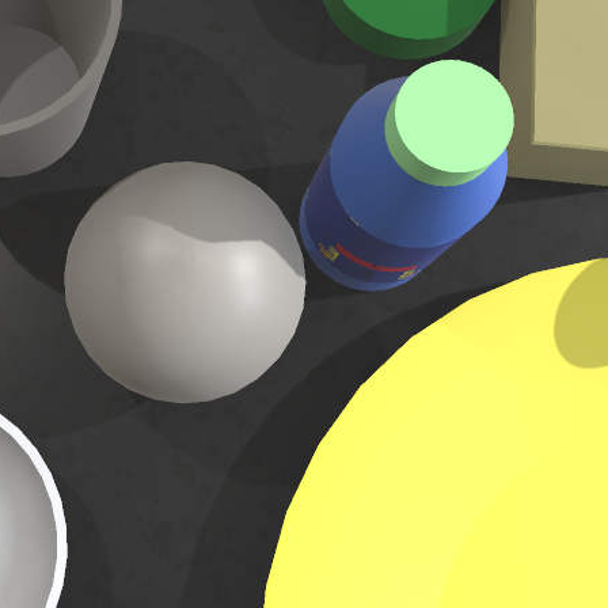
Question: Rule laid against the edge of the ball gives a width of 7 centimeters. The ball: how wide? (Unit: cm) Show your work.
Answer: Real size = 7.0 cm (given)
There's nothing to calculate: the width is 7.0 cm.
